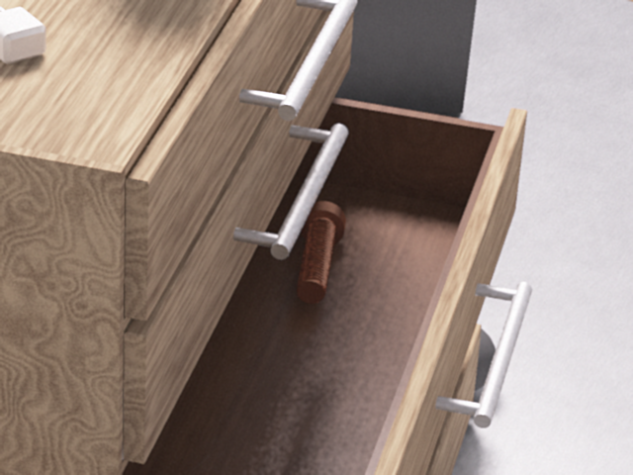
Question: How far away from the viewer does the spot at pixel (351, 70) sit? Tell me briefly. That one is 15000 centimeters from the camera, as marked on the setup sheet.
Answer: 15000 centimeters can't be right. It looks like about 210.6 centimeters.

